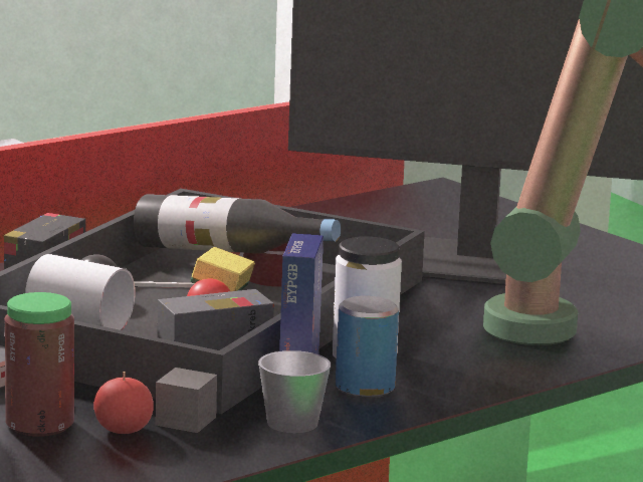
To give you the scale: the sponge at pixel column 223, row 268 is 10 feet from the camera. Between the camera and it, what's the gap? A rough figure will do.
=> 10 feet
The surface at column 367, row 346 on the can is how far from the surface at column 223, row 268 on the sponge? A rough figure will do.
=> 1 foot
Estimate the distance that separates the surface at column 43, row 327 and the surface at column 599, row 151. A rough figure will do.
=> 3 feet
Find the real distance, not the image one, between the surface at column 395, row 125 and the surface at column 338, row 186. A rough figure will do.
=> 2 feet
